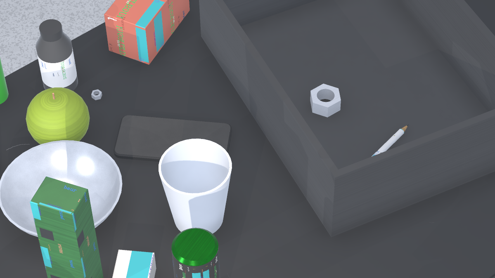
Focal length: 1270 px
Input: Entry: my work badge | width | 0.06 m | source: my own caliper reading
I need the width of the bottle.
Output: 0.05 m wide.
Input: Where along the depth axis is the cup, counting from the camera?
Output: Close to 1.61 m.
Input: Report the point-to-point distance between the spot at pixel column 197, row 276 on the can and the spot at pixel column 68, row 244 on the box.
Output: About 0.15 m.
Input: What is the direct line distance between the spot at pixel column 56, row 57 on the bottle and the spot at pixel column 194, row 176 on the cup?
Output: That's roughly 0.26 m.
